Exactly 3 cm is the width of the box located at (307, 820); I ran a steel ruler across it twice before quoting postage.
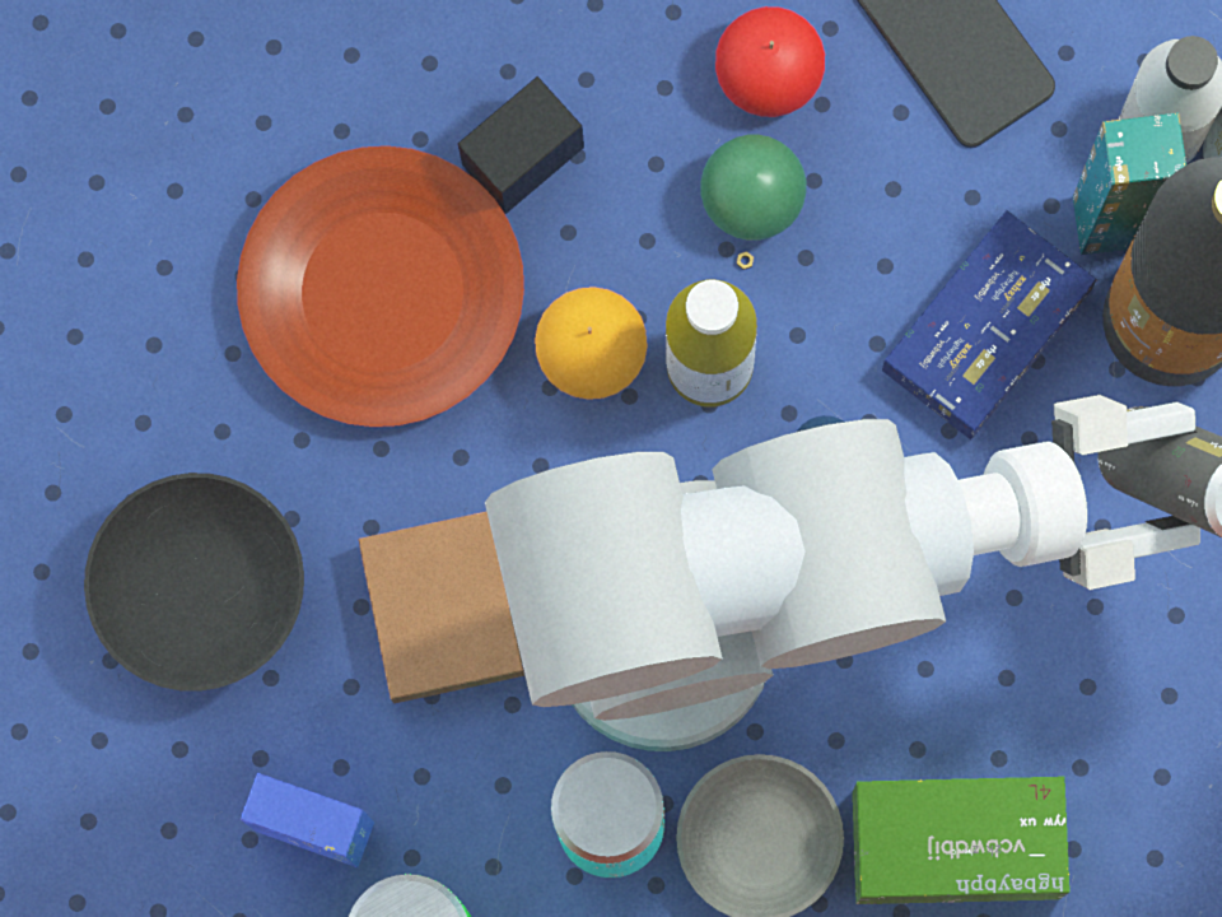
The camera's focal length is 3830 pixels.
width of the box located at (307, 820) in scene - 3 cm.
